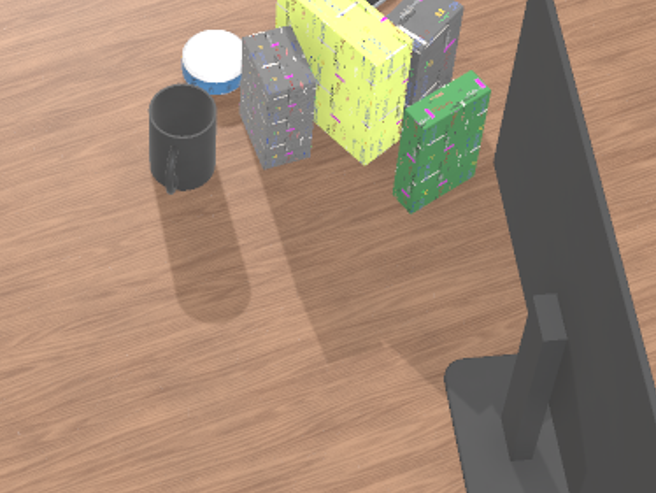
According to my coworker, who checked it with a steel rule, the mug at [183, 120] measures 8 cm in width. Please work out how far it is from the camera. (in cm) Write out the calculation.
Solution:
Actual span: about 8.0 cm (given)
Edges: (149, 139), (214, 139)
Span in pixels = 214 - 149 = 65 px
Focal length: about 2170 px
Depth = focal length * actual span / span in pixels = 2170 * 8.0 / 65 = 267.1 cm
